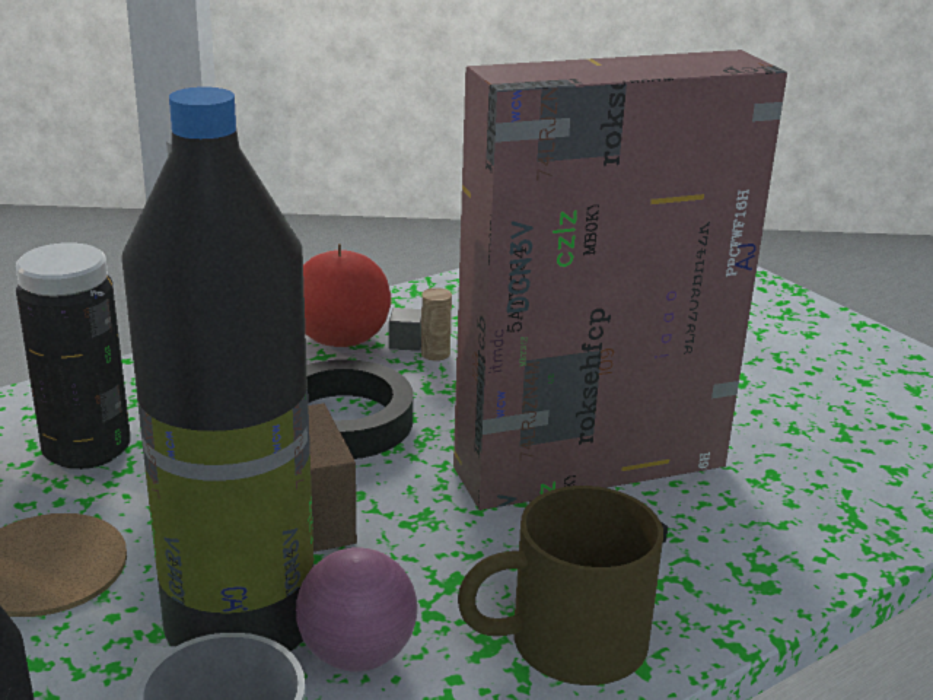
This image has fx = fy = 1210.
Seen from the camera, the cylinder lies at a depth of 97.6 centimeters.
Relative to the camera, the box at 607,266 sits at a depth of 75.2 centimeters.
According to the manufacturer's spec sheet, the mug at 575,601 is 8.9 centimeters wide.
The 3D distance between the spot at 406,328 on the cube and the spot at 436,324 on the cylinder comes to 3.3 centimeters.
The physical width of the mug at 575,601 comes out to 8.9 centimeters.
